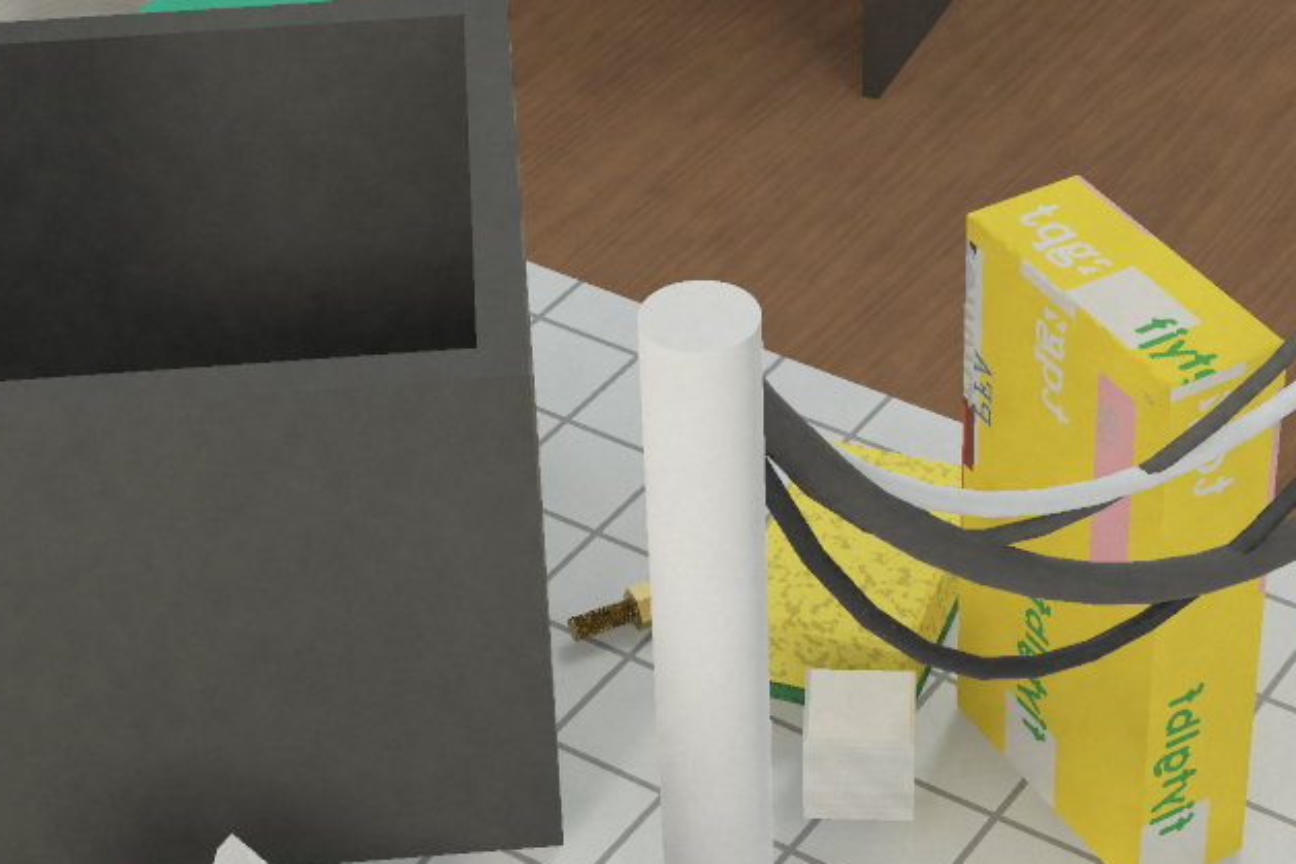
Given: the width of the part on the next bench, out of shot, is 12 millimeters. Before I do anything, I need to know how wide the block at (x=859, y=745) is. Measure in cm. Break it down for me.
Distance from the camera ≈ 92.4 cm
Edges: (803, 744), (912, 745)
Size in the image = sqrt((912 - 803)^2 + (745 - 744)^2) = 109 px
Focal length ≈ 3240 px
Actual size = distance from the camera * size in the image / focal length = 92.4 * 109 / 3240 = 3.1 cm
